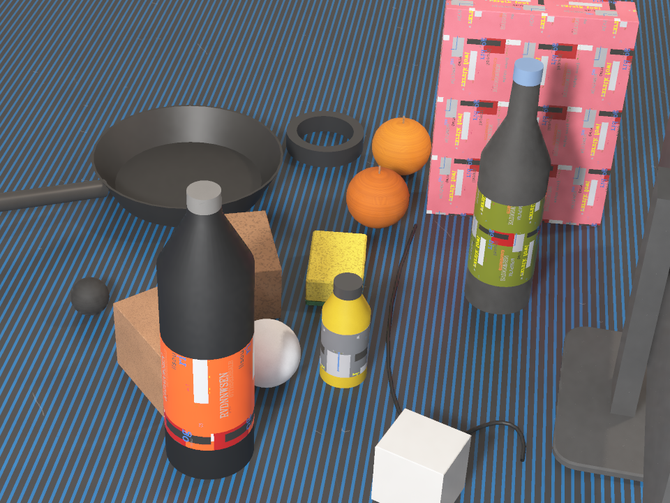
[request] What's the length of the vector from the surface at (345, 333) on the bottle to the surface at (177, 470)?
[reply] ~21.8 cm
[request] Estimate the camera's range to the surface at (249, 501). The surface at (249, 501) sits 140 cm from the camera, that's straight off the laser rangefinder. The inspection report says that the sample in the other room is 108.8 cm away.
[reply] 140 cm
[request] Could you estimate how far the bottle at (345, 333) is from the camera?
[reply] ~149.5 cm
